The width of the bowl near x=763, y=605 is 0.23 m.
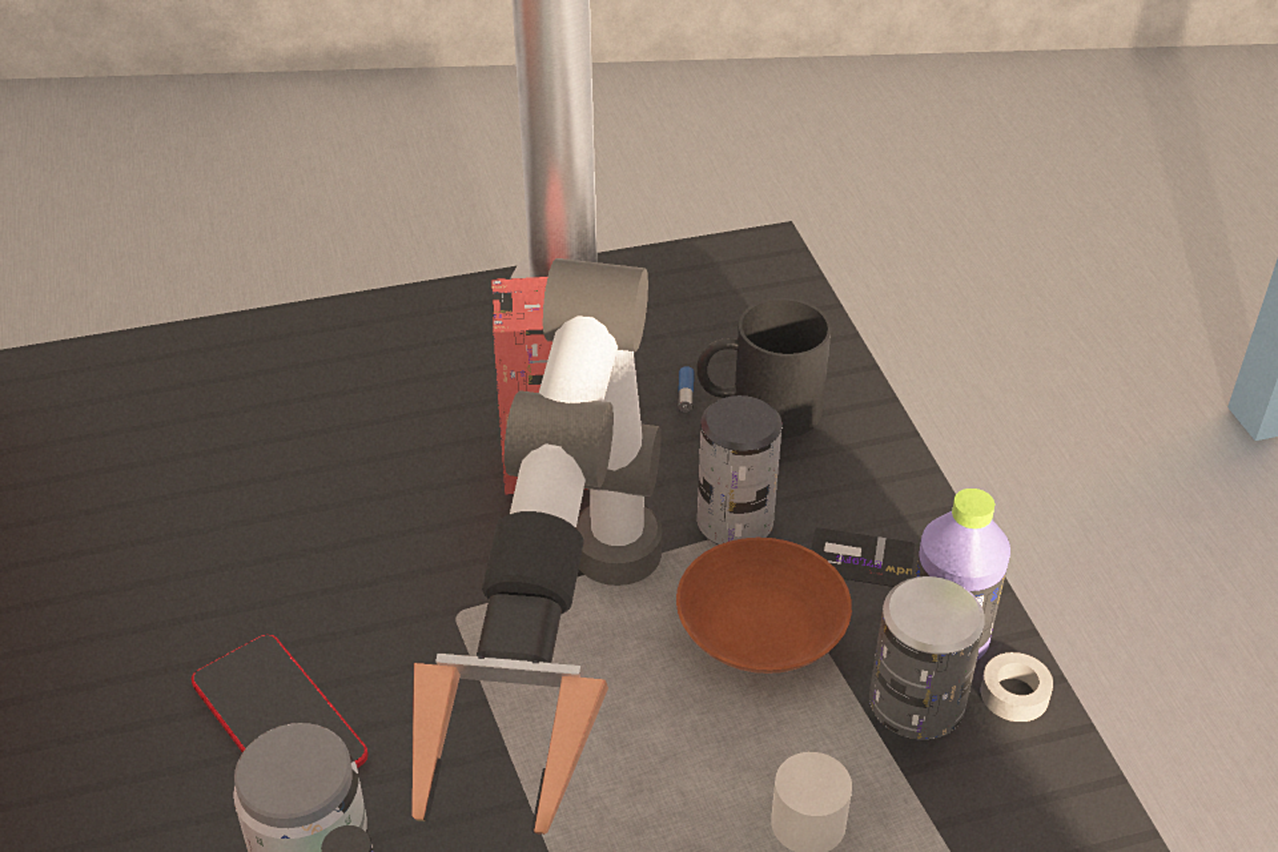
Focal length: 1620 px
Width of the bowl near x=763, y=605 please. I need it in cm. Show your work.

Actual span ≈ 23.0 cm, as given
There's nothing to calculate: the width is 23.0 cm.
